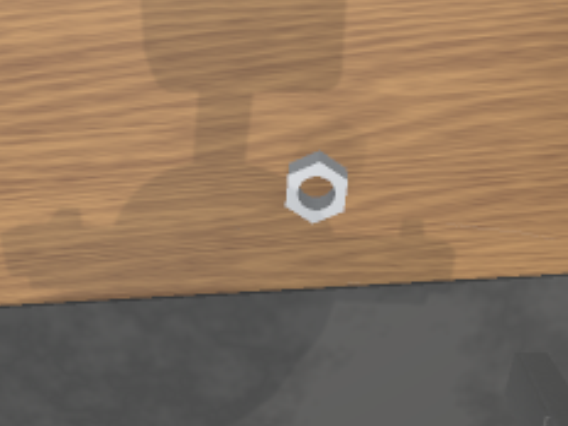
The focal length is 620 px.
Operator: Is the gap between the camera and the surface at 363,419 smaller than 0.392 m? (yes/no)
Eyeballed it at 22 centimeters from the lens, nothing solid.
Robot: yes
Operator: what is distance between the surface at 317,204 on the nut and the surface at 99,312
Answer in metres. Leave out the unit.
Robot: 0.096
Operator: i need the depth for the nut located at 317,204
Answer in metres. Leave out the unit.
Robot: 0.208
